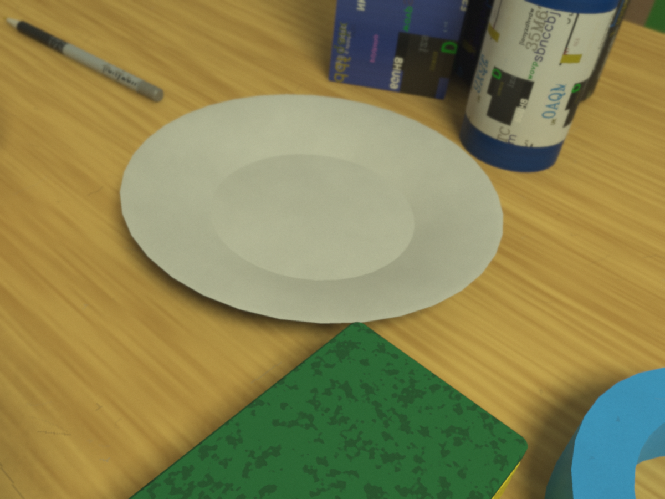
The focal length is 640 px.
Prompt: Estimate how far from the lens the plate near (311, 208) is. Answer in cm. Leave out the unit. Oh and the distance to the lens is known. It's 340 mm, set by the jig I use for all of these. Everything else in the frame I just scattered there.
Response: 34

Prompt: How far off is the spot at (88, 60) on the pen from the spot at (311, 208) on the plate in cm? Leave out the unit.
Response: 21

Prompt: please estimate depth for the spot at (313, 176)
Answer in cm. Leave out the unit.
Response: 36.3

